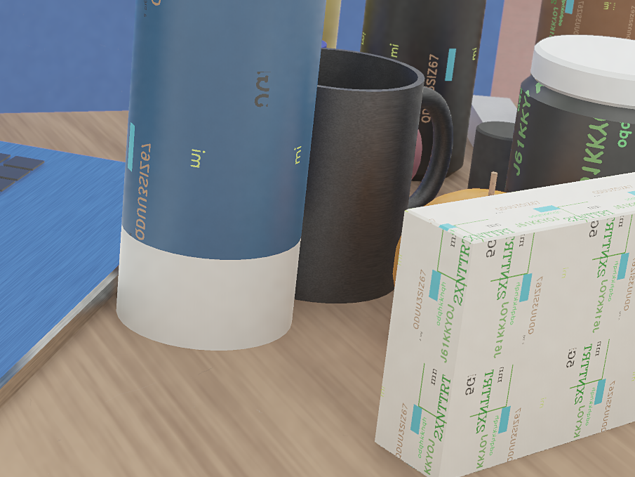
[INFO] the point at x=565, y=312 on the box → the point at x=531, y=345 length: 0.018 metres
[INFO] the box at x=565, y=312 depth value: 0.55 metres
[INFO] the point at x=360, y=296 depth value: 0.69 metres
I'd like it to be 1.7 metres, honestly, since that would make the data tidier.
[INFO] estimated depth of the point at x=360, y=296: 0.69 metres
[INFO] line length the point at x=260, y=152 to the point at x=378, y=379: 0.104 metres
